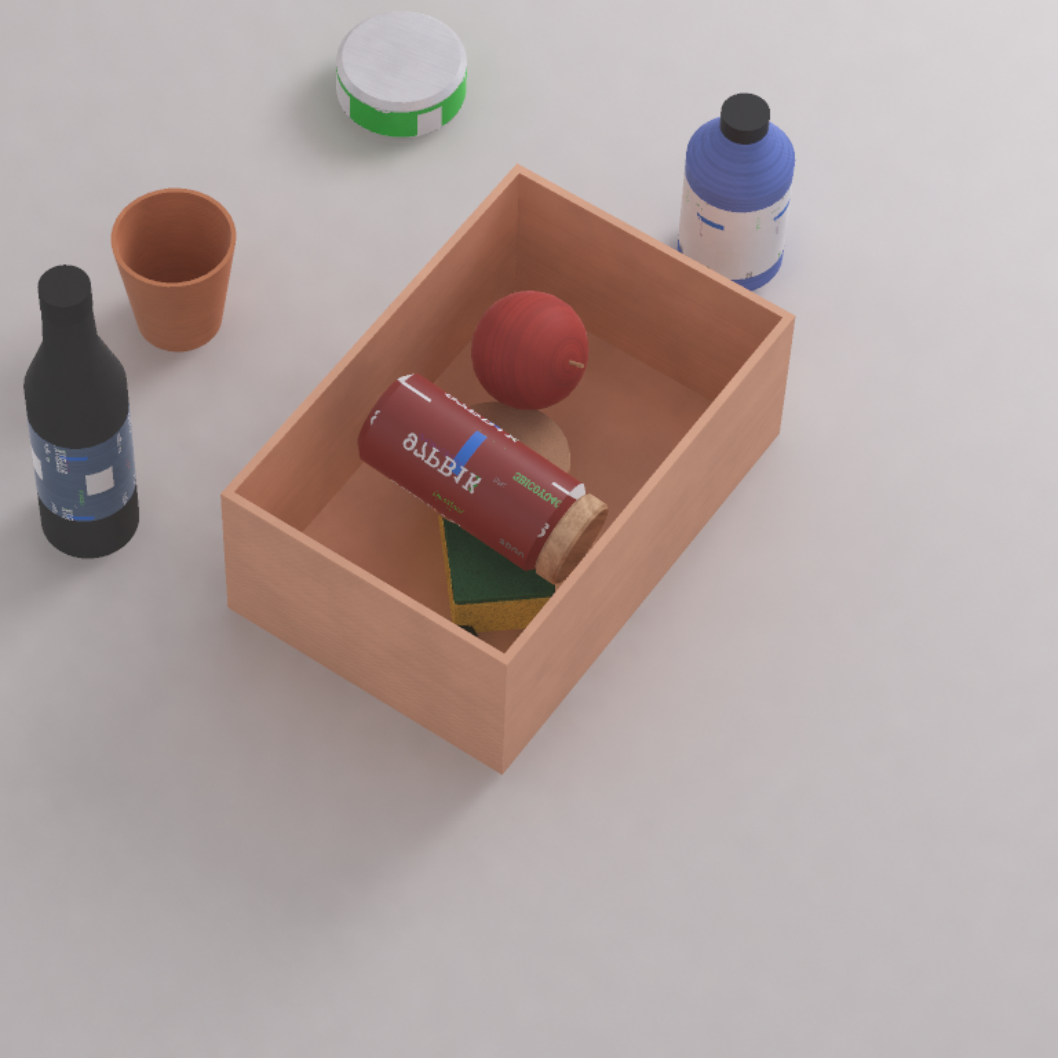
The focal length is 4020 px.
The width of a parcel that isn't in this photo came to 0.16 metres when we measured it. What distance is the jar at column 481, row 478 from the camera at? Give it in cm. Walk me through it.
Physical span: about 6.0 cm
Opposite edges: (451, 521), (509, 435)
Apparent span = sqrt((509 - 451)^2 + (521 - 435)^2) = 104 px
Depth = focal length * physical span / apparent span = 4020 * 6.0 / 104 = 231.9 cm
